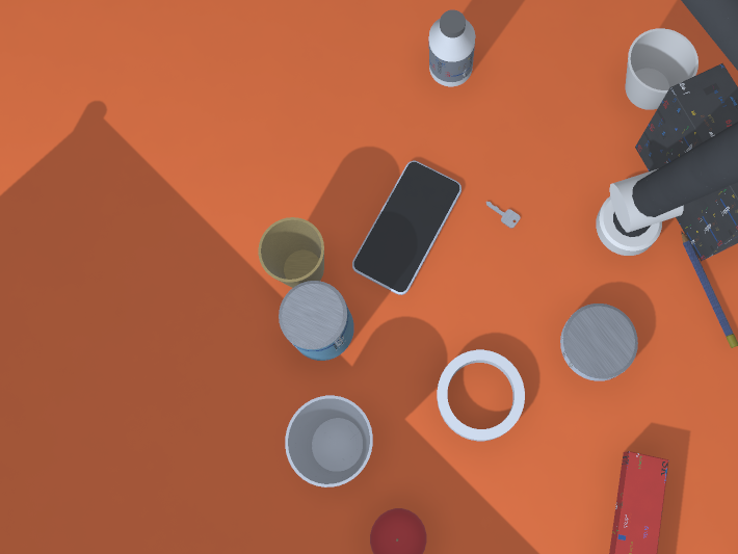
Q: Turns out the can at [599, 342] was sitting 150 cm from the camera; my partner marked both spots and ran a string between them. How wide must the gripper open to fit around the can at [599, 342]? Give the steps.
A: Distance ≈ 150.0 cm (from the question)
Endpoints: (572, 315), (626, 369)
Apparent span = √((626 − 572)² + (369 − 315)²) = 76 px
Focal length ≈ 1020 px
Physical span = distance × apparent span / focal length = 150.0 × 76 / 1020 = 11.2 cm
